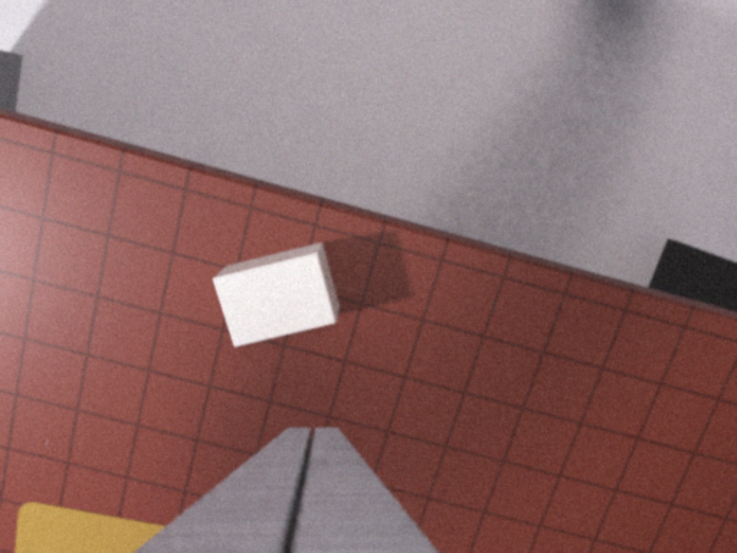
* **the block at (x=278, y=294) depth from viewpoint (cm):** 31
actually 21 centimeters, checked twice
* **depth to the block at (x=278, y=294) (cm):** 21
